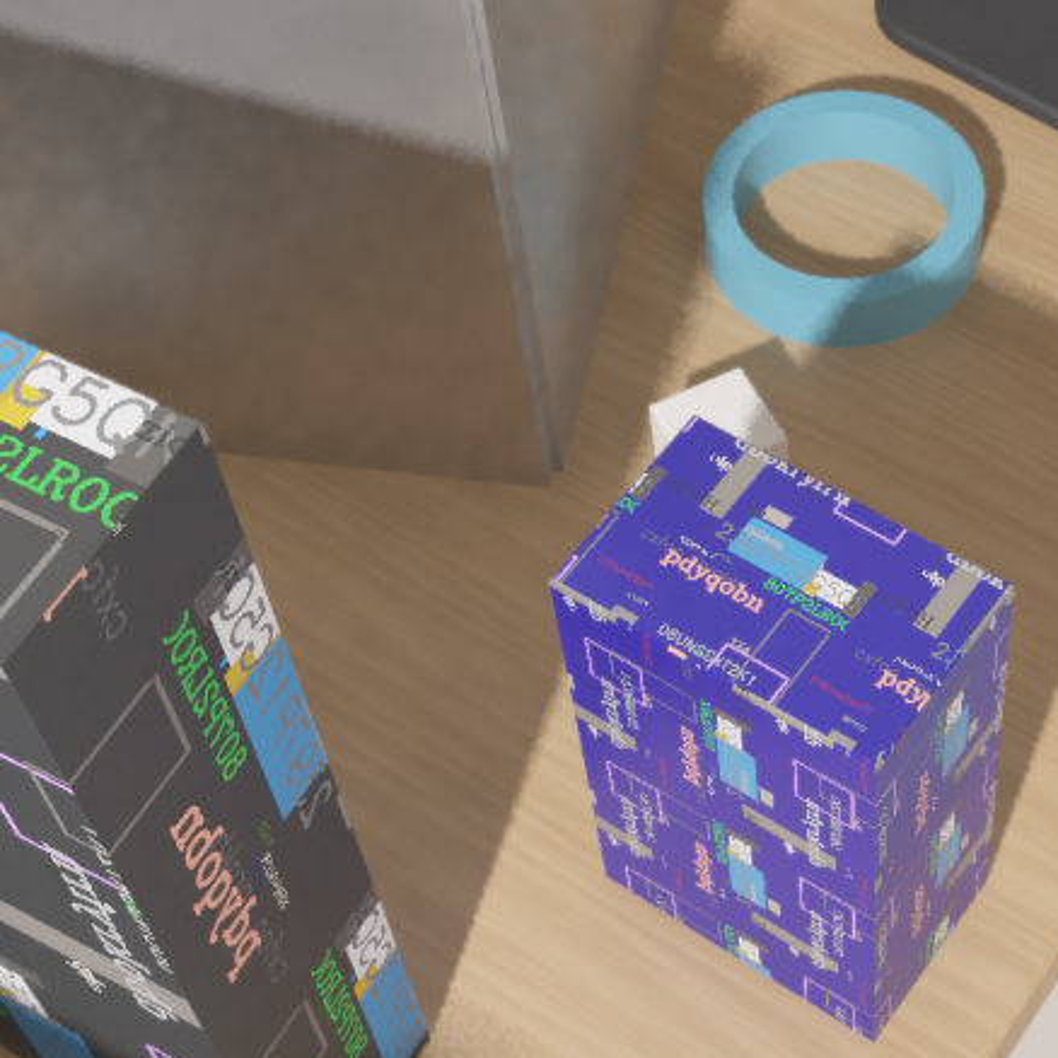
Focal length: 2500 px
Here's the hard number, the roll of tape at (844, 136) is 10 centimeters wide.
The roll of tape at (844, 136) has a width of 10 centimeters.
